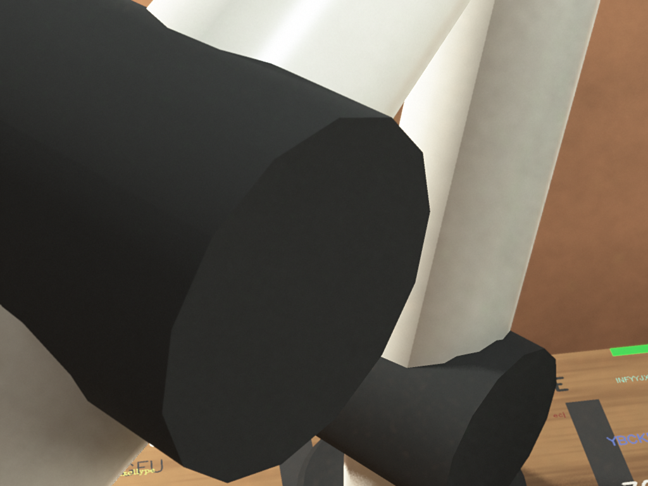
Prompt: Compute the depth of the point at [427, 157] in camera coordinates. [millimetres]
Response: 595 millimetres

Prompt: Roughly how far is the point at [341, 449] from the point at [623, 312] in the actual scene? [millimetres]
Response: 647 millimetres

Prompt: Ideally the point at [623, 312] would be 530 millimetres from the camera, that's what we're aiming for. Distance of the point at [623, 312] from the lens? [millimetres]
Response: 1258 millimetres

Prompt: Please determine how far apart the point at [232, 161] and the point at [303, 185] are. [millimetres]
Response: 19 millimetres

